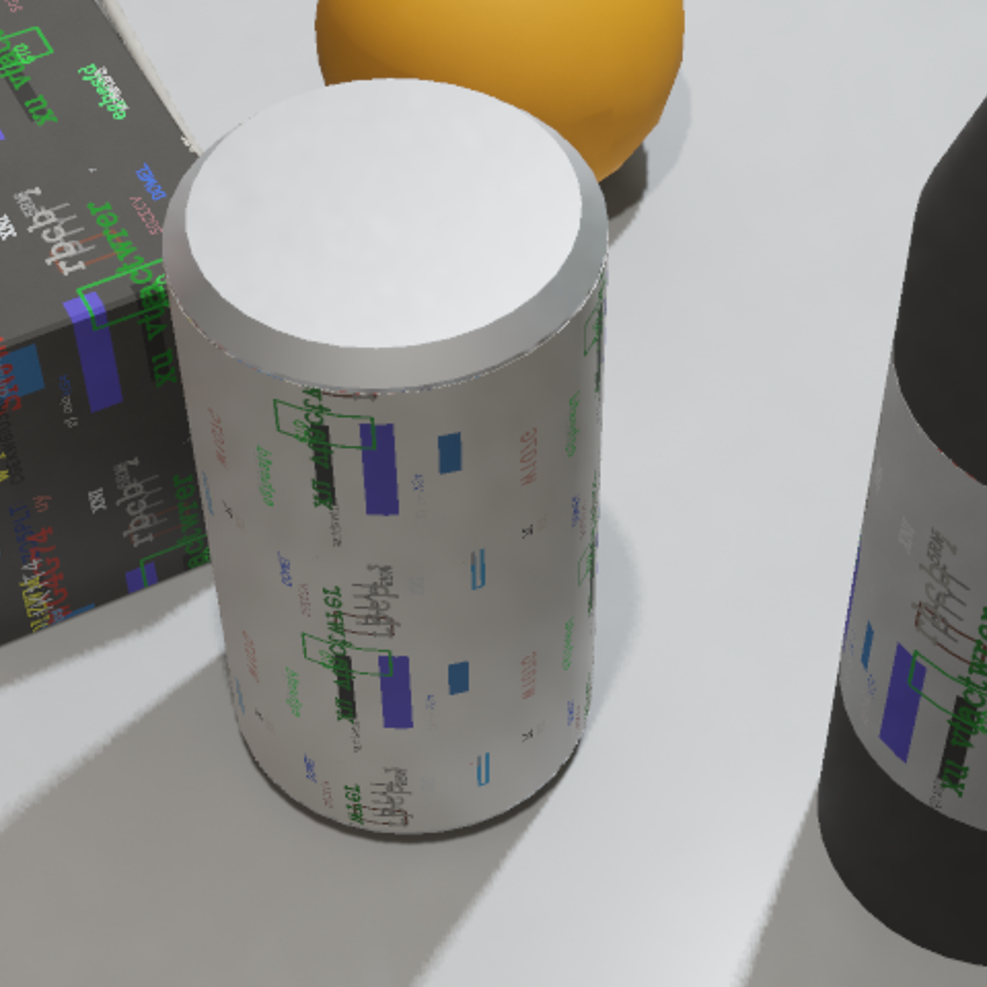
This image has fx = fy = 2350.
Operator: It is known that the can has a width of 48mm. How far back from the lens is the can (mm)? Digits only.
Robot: 256
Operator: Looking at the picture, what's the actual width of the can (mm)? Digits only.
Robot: 48
